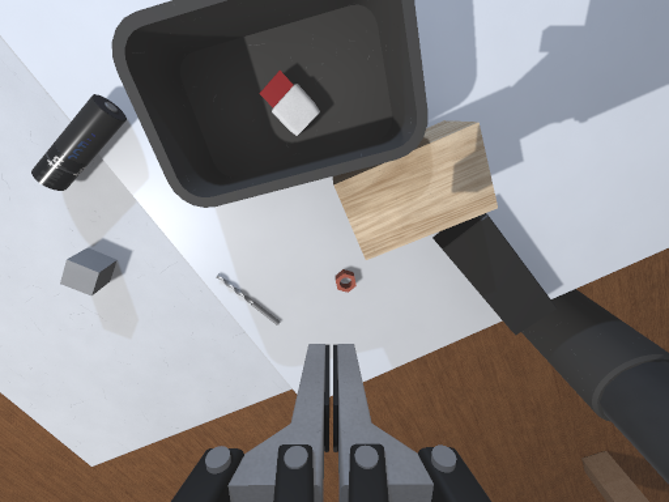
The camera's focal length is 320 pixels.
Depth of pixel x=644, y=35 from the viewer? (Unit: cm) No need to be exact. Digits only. 21
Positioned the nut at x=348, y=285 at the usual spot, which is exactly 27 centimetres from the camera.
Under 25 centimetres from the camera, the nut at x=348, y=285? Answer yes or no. No.
